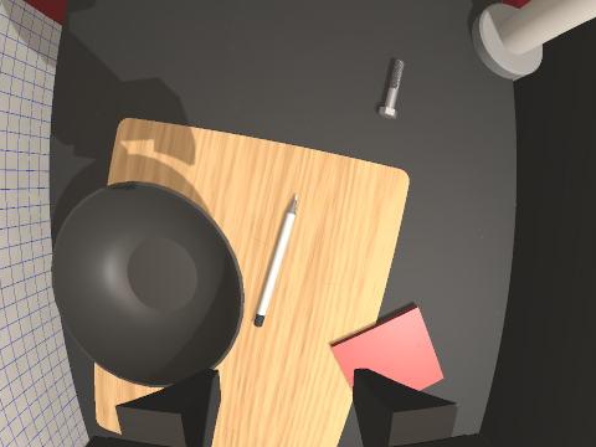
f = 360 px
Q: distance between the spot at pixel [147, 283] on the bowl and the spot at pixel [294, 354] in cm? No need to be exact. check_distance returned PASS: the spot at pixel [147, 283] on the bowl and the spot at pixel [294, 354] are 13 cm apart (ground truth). 13 cm.
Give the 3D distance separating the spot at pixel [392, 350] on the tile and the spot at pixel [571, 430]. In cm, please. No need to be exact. ~34 cm.
